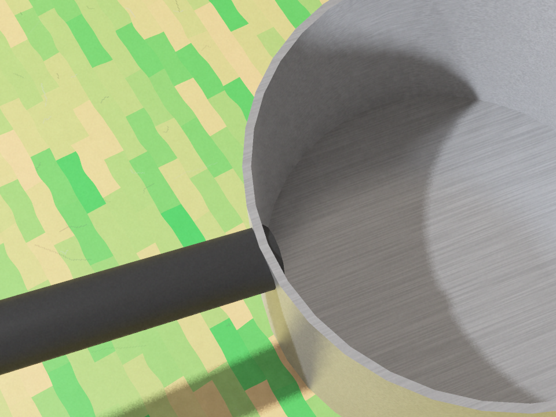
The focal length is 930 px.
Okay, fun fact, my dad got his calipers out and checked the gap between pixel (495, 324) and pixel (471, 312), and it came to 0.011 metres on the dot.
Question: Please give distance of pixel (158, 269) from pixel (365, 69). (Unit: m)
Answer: 0.149

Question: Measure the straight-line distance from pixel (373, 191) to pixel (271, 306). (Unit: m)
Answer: 0.09

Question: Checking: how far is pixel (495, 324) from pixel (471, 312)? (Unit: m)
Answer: 0.011

